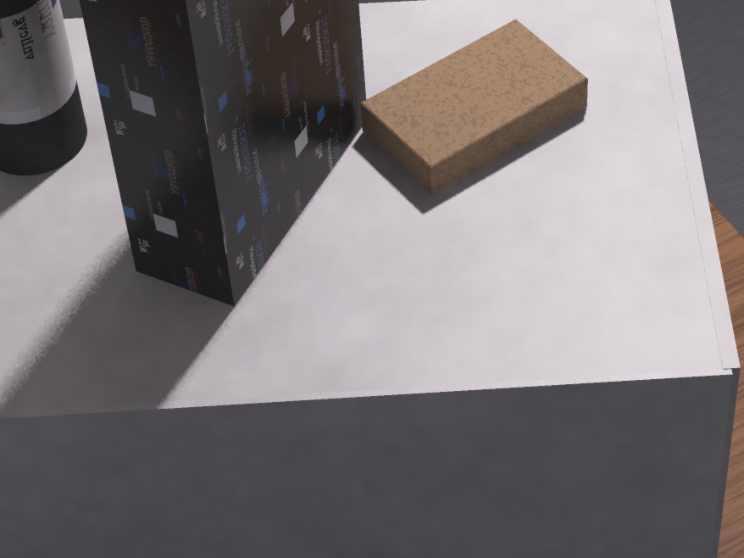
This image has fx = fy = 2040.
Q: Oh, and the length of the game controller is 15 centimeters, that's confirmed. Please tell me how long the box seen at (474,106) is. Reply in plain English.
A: I'd say 11.4 centimeters.
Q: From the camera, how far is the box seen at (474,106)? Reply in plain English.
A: About 112.6 centimeters.
